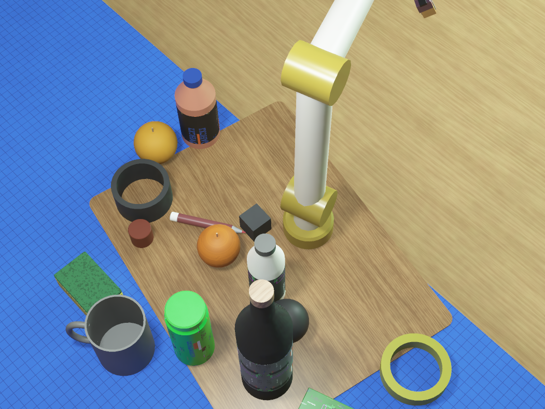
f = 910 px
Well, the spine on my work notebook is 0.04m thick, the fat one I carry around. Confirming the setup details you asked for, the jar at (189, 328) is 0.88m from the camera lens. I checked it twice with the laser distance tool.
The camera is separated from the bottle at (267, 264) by 0.92m.
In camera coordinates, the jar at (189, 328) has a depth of 0.88m.
